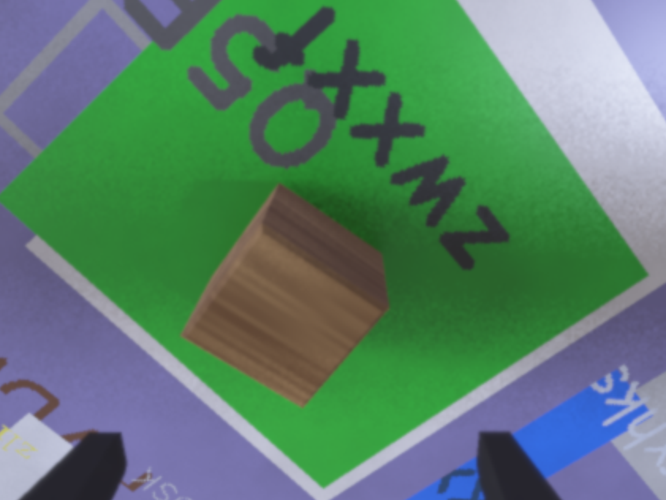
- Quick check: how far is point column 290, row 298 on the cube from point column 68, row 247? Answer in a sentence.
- The direct distance between point column 290, row 298 on the cube and point column 68, row 247 works out to 9 cm.
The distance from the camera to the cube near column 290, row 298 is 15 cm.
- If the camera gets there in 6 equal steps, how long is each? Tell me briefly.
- Going by the figure you gave, it's 2.5 cm.
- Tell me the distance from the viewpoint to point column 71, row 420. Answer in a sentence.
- Point column 71, row 420 has a depth from the camera of 21.9 cm.
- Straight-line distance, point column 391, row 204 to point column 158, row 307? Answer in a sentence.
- In the real scene, point column 391, row 204 and point column 158, row 307 are separated by 9 cm, point to point.
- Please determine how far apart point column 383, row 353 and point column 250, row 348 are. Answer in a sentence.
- Measured in 3D, the distance from point column 383, row 353 to point column 250, row 348 is 6.4 cm.
